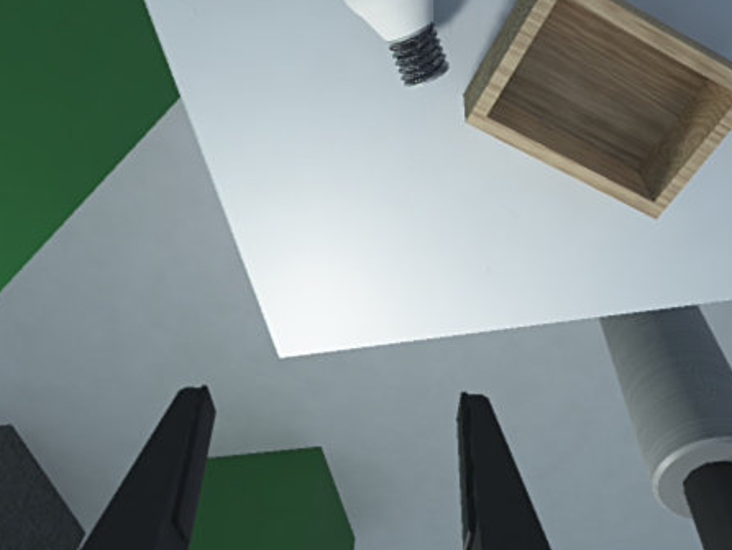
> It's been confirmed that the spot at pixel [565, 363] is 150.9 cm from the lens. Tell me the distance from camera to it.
150.9 cm
